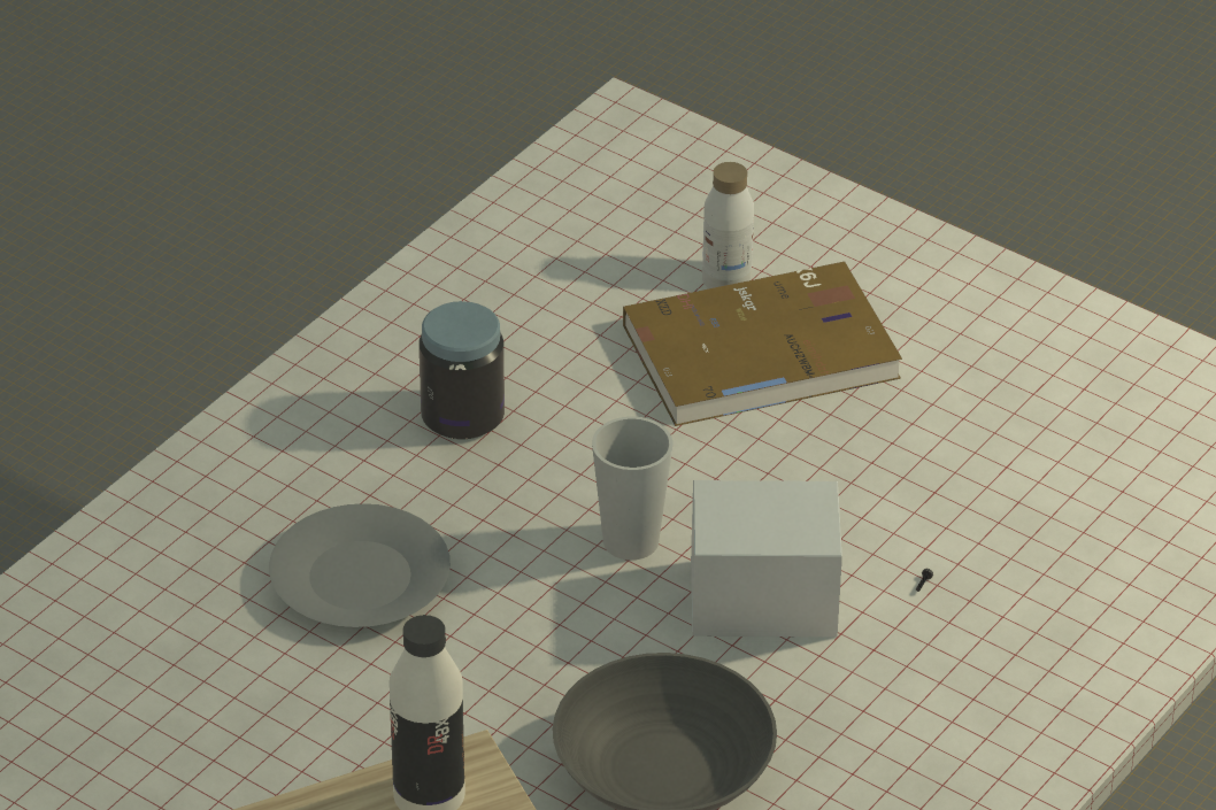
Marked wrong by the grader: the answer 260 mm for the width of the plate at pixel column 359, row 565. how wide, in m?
Roughly 0.15 m.
